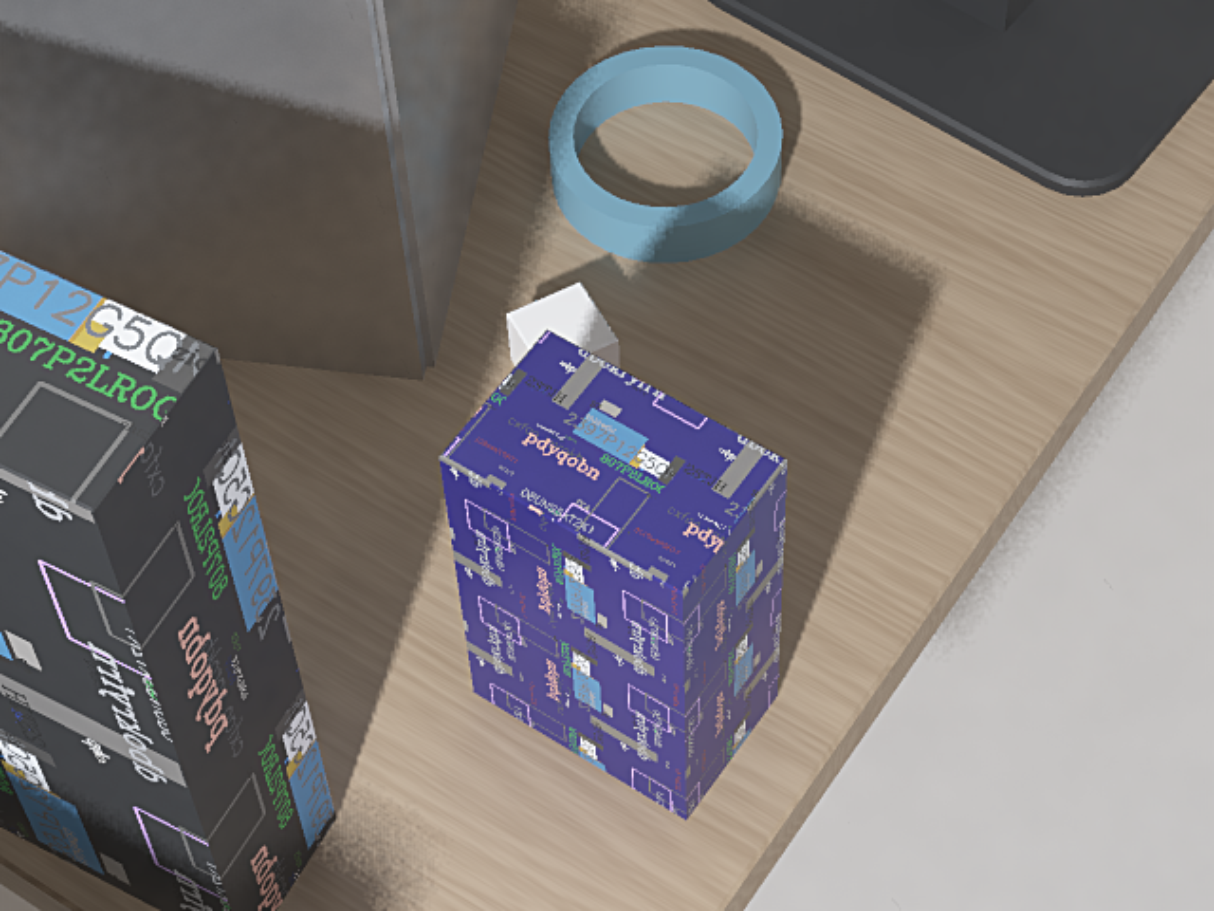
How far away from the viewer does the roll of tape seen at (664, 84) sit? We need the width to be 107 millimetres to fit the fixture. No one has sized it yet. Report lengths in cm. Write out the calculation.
Real span ~ 9.4 cm
Endpoints: (551, 154), (780, 154)
Span in the image = 780 - 551 = 229 px
Focal length ~ 2800 px
Depth = focal length * real span / span in the image = 2800 * 9.4 / 229 = 114.9 cm
